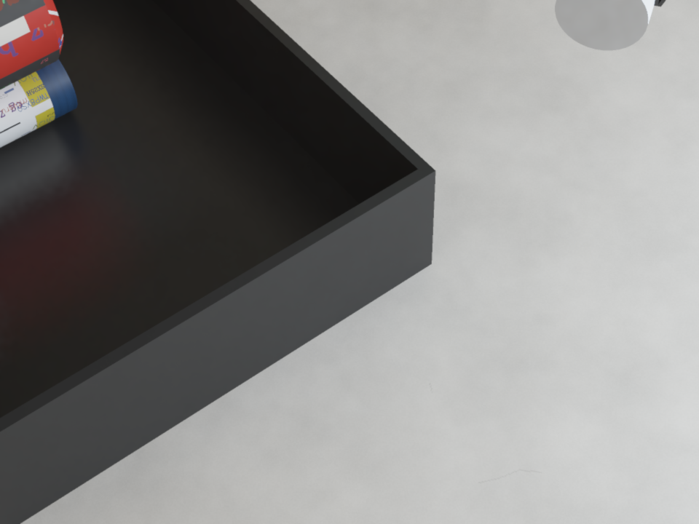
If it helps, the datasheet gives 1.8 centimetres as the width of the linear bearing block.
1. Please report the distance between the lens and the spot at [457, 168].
75.5 centimetres
